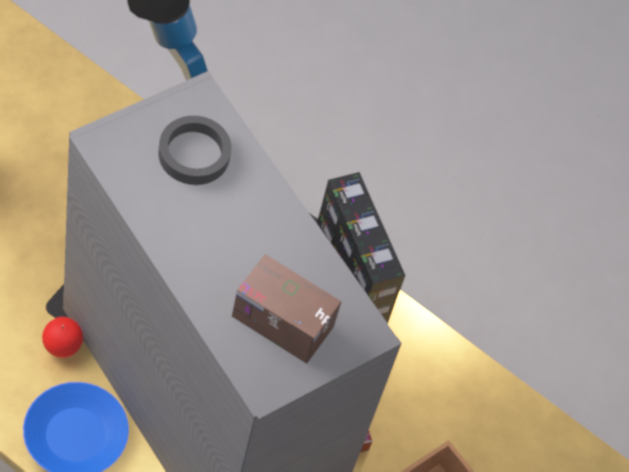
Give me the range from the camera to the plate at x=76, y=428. 285 cm.
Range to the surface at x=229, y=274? 244 cm.
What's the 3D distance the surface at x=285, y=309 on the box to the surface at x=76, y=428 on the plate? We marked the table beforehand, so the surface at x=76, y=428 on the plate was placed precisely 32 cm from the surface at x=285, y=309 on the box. 32 cm.
